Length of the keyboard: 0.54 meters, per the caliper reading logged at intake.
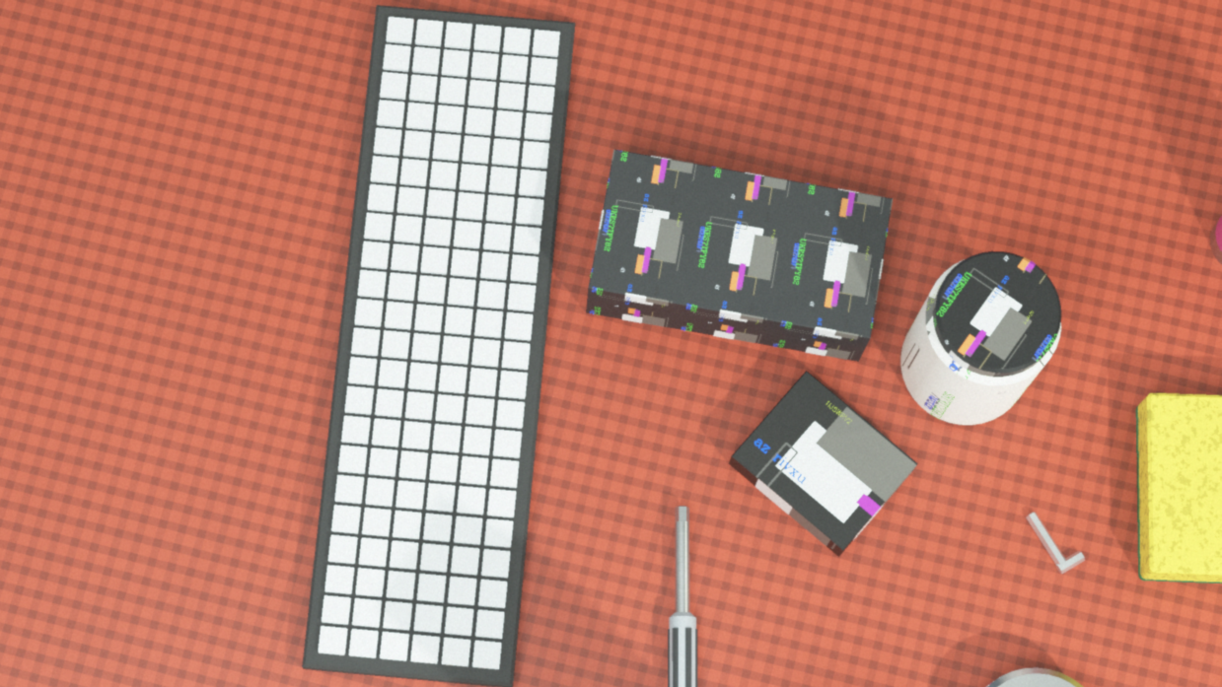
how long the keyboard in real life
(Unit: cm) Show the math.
True size = 54.0 cm (given)
So the length is 54.0 cm.
